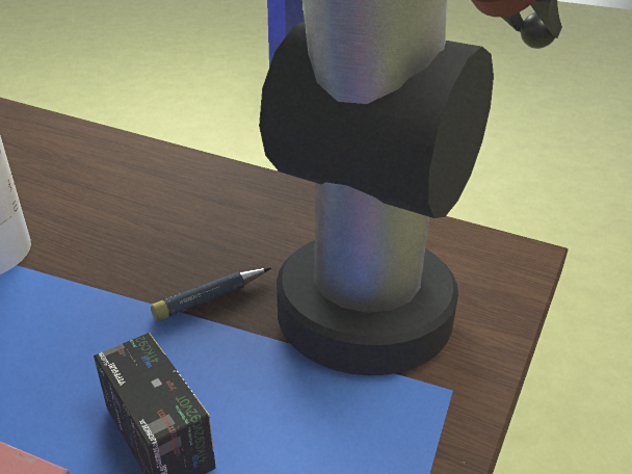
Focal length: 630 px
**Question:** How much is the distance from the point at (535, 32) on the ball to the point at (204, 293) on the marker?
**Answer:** 466 millimetres

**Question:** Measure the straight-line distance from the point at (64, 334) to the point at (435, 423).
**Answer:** 263 millimetres

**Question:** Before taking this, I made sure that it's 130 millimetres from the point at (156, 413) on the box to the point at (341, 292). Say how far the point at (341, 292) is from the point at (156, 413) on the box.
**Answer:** 130 millimetres

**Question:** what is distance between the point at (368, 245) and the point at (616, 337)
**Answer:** 1196 millimetres

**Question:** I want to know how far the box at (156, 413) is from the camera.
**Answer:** 299 millimetres

